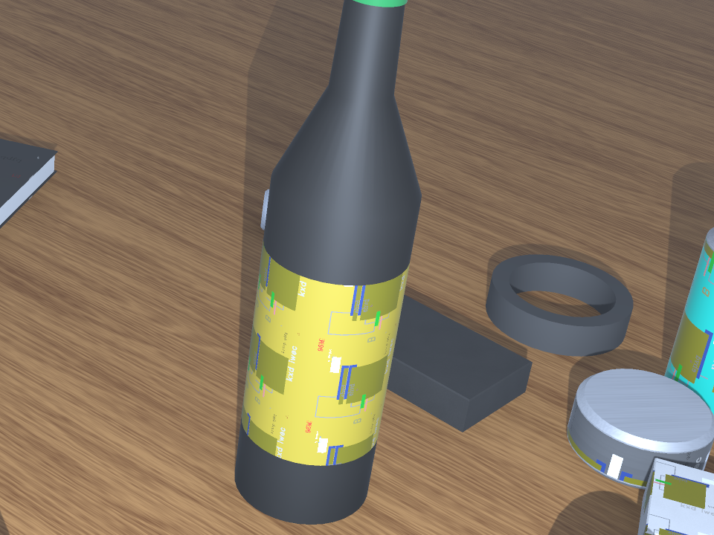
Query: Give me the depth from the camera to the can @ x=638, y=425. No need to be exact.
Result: 80 cm
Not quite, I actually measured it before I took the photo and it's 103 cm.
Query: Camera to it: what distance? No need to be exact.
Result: 103 cm
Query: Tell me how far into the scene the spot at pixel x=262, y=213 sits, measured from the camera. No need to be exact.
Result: 130 cm
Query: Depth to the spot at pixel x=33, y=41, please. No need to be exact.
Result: 167 cm
